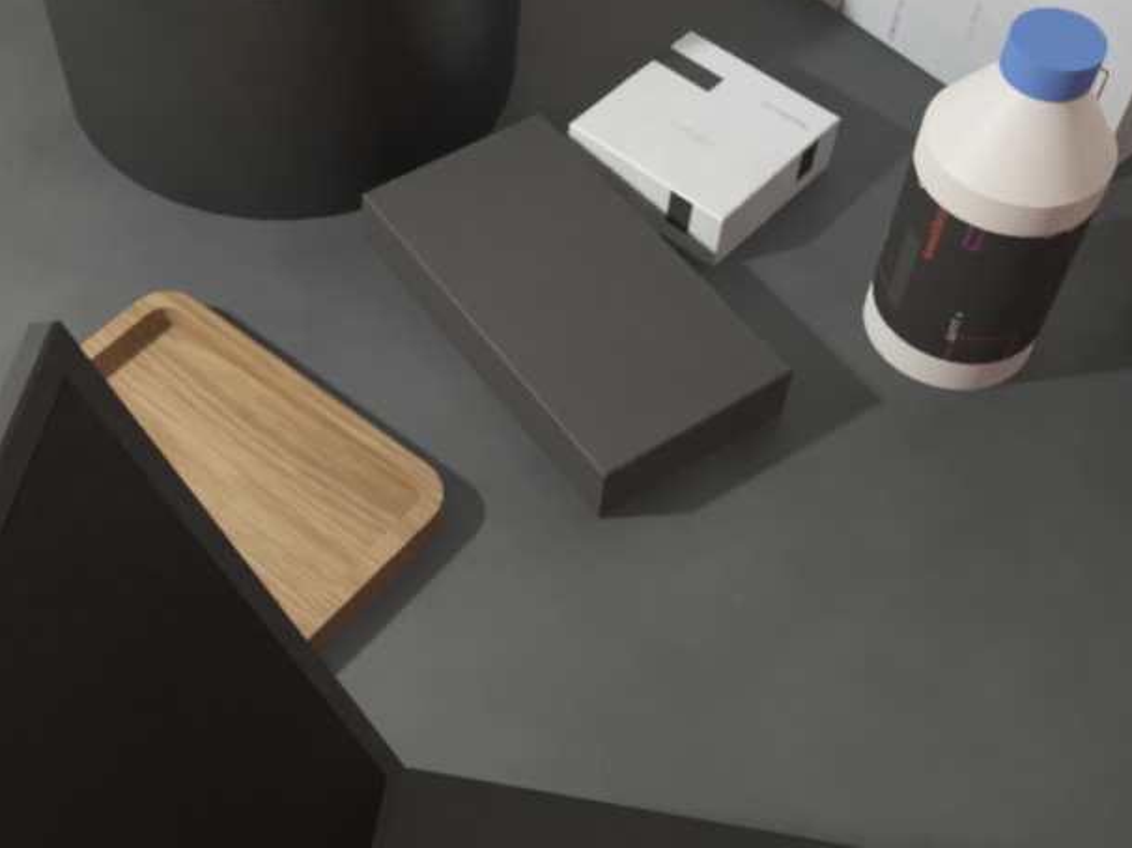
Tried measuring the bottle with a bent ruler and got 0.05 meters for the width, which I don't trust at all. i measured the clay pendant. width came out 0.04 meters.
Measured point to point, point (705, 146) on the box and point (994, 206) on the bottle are 0.14 meters apart.
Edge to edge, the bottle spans 0.06 meters.
